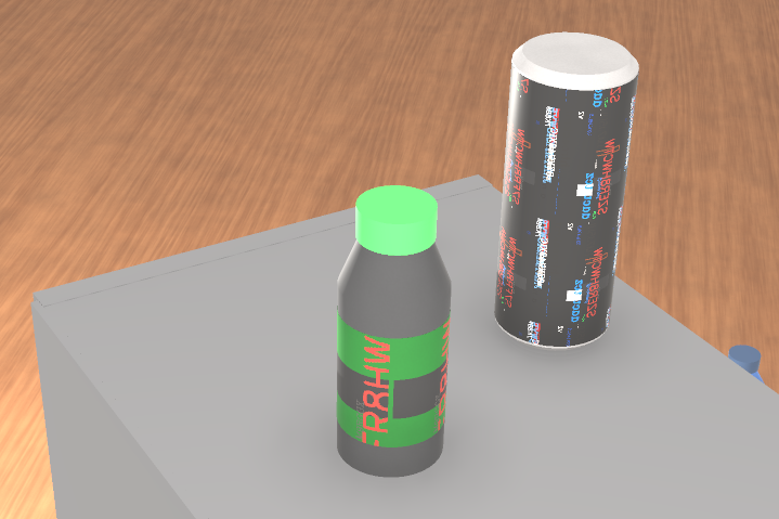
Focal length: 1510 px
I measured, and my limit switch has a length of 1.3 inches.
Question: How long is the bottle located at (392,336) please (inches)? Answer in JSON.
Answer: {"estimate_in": 4.6}

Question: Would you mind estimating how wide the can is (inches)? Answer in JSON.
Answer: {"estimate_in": 2}

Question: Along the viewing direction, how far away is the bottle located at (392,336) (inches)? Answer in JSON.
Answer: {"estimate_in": 22.1}

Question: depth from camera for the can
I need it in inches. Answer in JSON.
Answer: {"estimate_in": 24.8}

